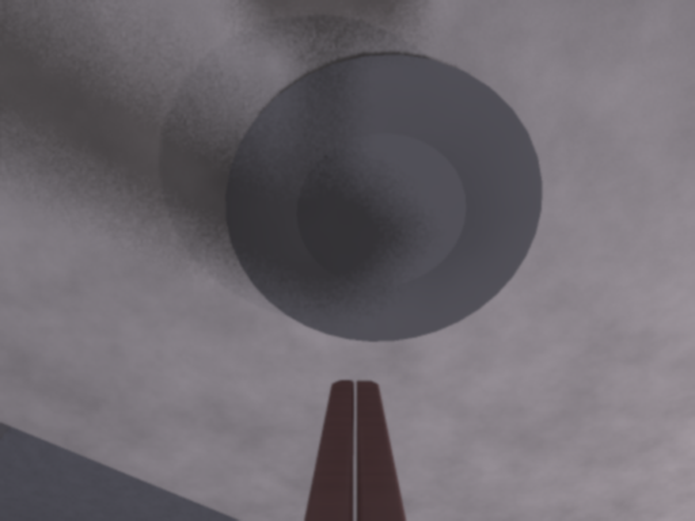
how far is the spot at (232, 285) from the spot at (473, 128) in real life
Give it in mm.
I'd say 167 mm.
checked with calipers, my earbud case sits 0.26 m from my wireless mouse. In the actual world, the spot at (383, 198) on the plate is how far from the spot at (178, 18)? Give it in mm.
The distance is about 127 mm.
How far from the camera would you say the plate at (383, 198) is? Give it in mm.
Approximately 224 mm.
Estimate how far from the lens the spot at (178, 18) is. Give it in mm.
It's 183 mm away.
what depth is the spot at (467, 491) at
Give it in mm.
387 mm.
